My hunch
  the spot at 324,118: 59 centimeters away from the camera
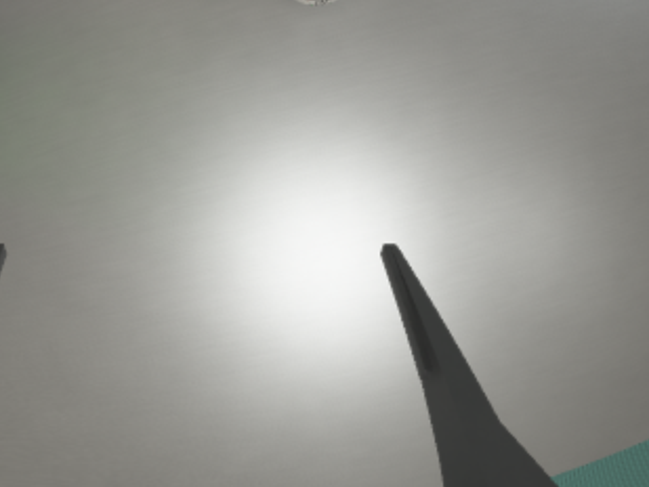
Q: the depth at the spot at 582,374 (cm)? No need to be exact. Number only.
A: 47
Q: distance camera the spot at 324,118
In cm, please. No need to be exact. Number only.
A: 38
